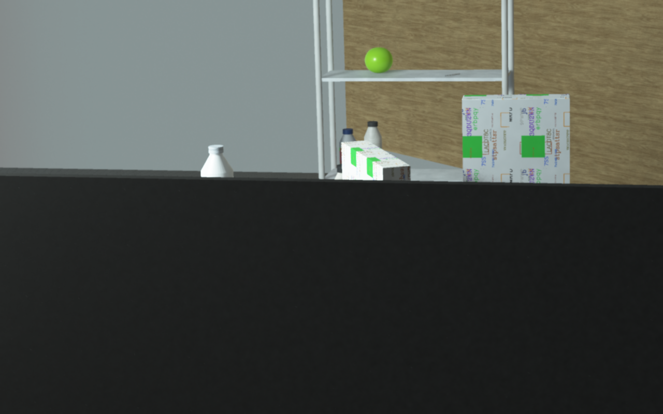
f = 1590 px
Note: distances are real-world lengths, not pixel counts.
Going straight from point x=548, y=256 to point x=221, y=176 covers 107 cm.
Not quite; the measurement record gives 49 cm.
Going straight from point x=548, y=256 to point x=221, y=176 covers 49 cm.
